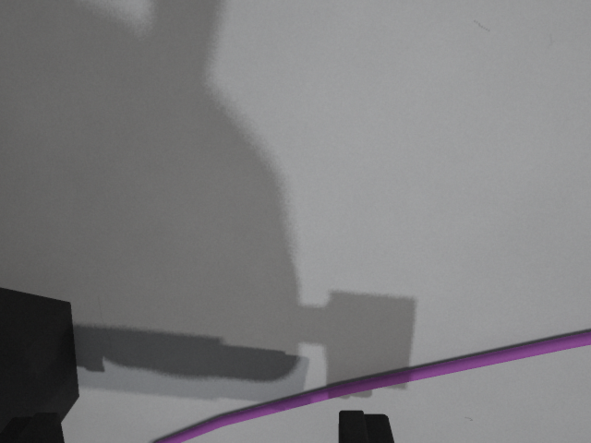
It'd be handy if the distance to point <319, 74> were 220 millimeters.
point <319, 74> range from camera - 122 millimeters
